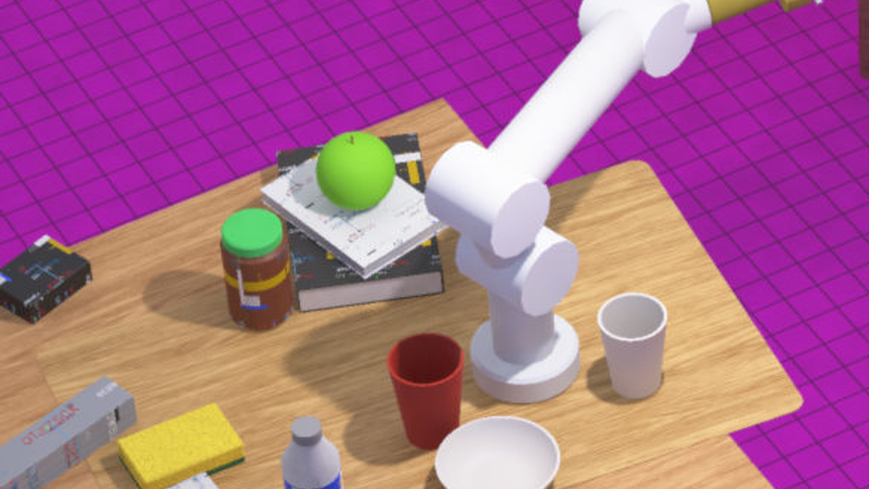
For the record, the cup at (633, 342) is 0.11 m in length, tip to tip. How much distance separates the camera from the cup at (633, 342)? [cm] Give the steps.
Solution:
Real size = 11.0 cm (from the question)
Endpoints: (632, 293), (632, 397)
Size in pixels = 397 - 293 = 104 px
Focal length ≈ 5060 px
Depth = focal length · real size / size in pixels = 5060 · 11.0 / 104 = 535.2 cm
